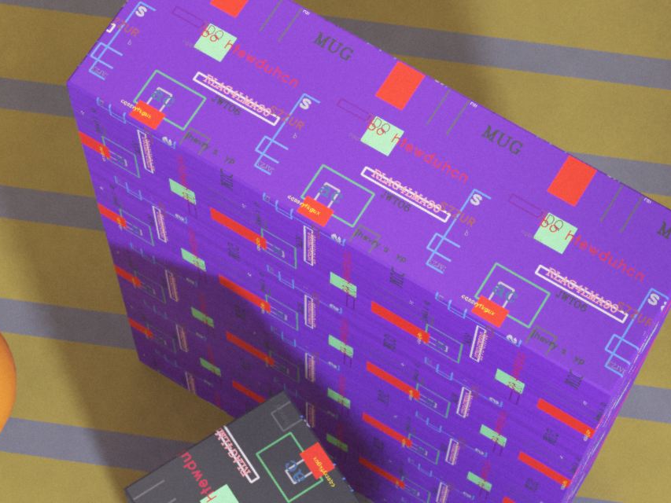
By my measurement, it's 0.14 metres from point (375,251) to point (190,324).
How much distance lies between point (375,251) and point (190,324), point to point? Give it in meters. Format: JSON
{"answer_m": 0.14}
